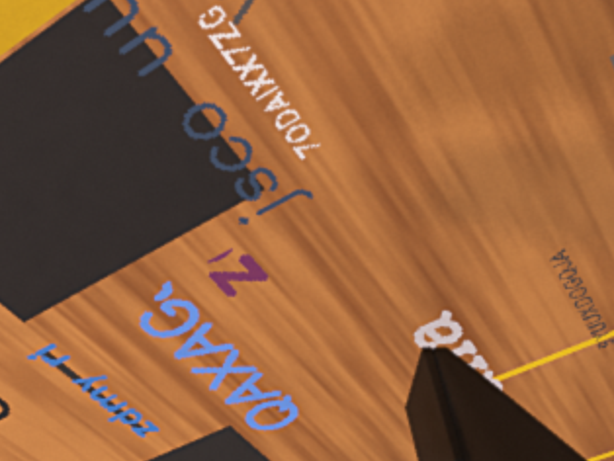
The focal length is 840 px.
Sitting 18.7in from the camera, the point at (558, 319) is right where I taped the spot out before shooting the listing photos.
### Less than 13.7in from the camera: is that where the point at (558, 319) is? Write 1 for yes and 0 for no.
0

